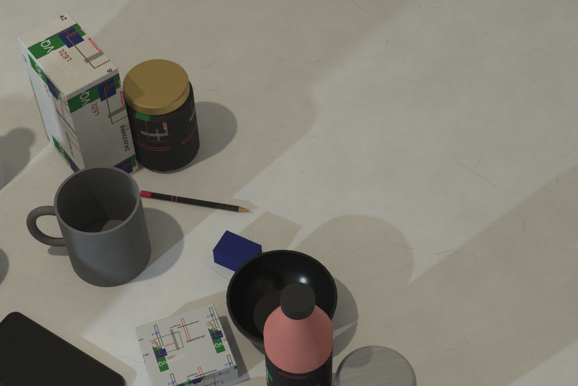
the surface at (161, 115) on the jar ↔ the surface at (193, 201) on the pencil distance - 11 cm
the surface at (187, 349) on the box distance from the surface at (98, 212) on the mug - 20.7 cm
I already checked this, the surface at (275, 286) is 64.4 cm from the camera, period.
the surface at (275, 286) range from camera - 64.4 cm
